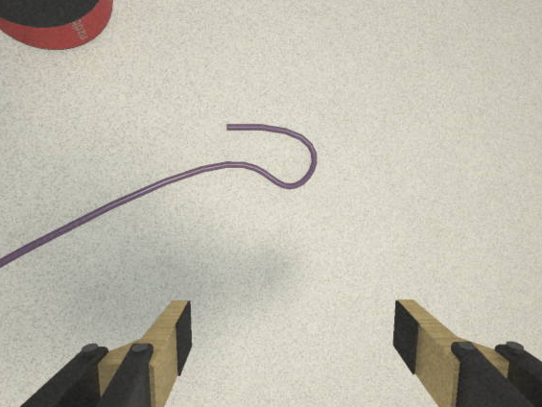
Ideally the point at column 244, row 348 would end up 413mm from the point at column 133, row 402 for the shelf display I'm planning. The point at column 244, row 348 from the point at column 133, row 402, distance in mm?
185mm.
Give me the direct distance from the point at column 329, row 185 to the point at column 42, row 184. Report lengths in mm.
219mm.
